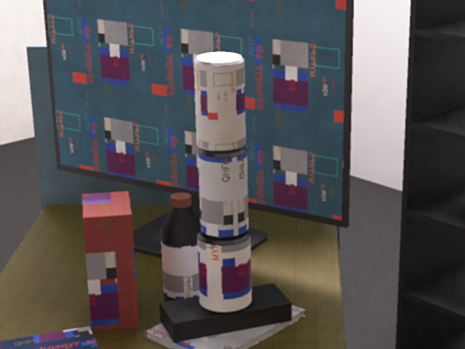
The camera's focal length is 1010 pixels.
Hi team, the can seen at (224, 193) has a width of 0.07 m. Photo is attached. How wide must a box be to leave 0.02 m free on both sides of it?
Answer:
That comes to 0.11 m.
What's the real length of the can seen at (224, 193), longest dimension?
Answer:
The overall length of the can seen at (224, 193) works out to 0.13 m.
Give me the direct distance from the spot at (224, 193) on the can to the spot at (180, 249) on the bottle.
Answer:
In the real scene, the spot at (224, 193) on the can and the spot at (180, 249) on the bottle are separated by 0.19 m, point to point.
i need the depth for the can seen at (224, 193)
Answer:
In camera coordinates, the can seen at (224, 193) has a depth of 1.48 m.
